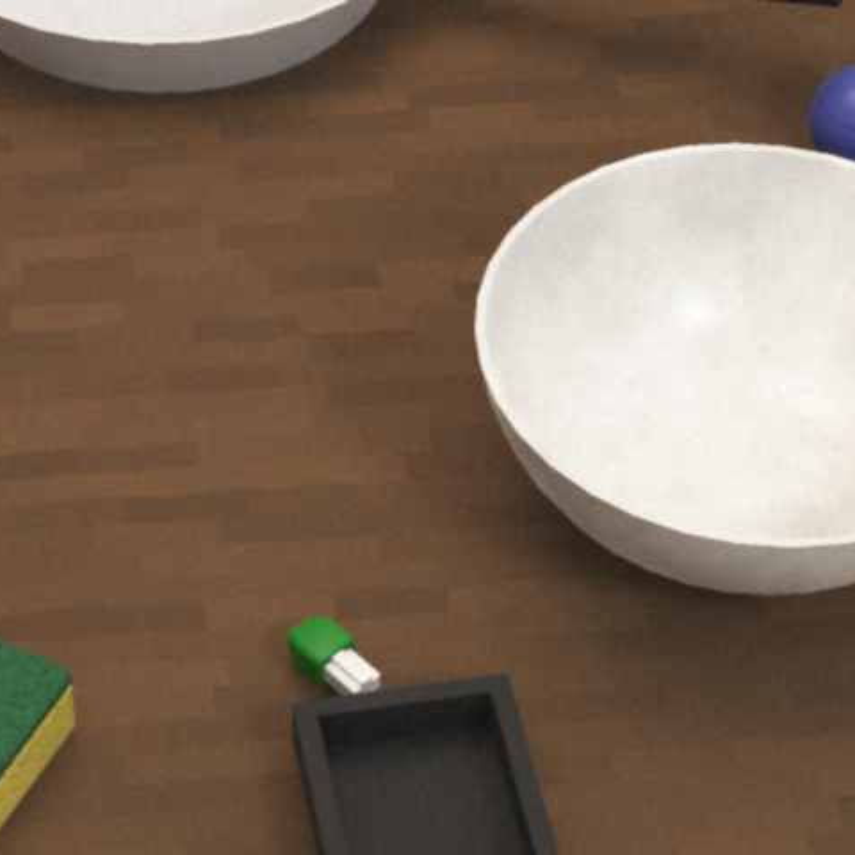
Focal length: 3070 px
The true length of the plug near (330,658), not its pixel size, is 3.3 cm.
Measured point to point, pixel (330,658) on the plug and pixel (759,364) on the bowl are 21.2 cm apart.
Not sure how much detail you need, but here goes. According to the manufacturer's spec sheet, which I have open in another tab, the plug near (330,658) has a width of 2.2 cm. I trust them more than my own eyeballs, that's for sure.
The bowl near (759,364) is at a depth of 122.4 cm.
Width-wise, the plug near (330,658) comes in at 2.2 cm.
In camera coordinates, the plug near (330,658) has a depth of 111.4 cm.
